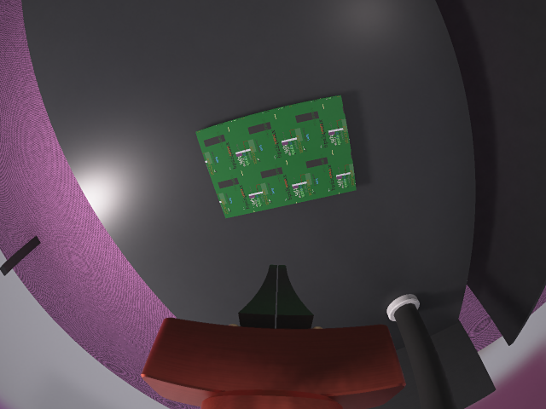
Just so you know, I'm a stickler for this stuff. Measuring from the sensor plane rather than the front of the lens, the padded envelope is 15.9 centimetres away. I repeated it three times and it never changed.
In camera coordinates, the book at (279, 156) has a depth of 36 centimetres.
